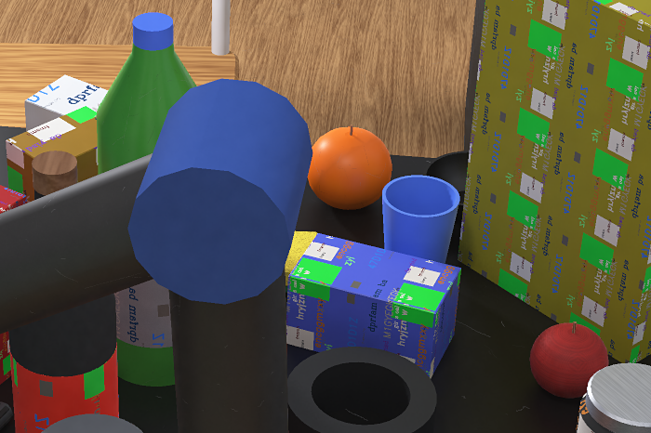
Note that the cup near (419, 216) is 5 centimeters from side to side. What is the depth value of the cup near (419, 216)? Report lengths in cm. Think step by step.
Actual span = 5.0 cm, as given
Edge pixels: (382, 207), (453, 223)
Span in the image = √((453 - 382)² + (223 - 207)²) = 73 px
Focal length ≈ 1800 px
Depth = focal length × actual span / span in the image = 1800 × 5.0 / 73 = 123.3 cm
